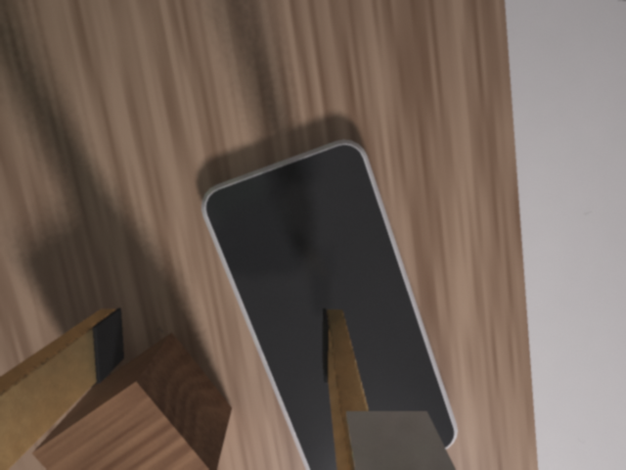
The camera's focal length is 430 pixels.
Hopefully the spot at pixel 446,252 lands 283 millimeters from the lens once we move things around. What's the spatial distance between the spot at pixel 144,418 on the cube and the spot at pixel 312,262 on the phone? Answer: Looks like 80 millimeters.
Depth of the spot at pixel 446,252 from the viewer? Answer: Estimated at 183 millimeters.
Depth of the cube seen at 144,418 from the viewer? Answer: Approximately 142 millimeters.
